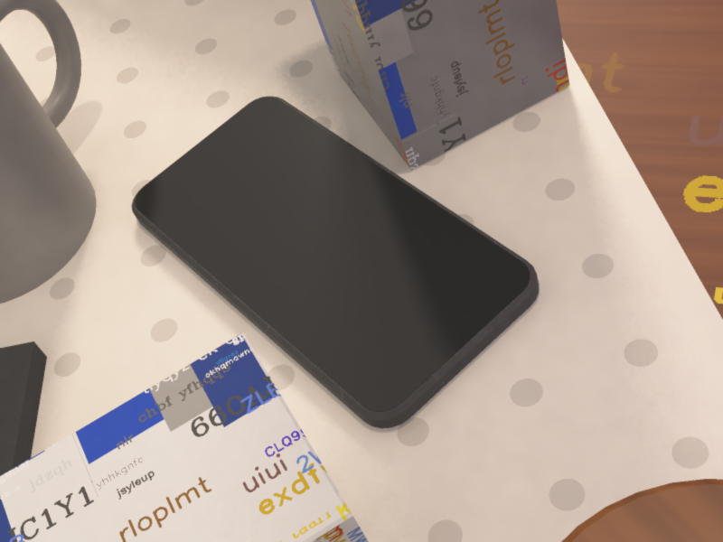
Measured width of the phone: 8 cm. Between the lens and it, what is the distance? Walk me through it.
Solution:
Physical span ≈ 8.0 cm (as stated)
Edge pixels: (261, 331), (398, 176)
Apparent span = √((398 - 261)² + (331 - 176)²) = 207 px
Focal length ≈ 1150 px
Depth = focal length · physical span / apparent span = 1150 · 8.0 / 207 = 44.4 cm
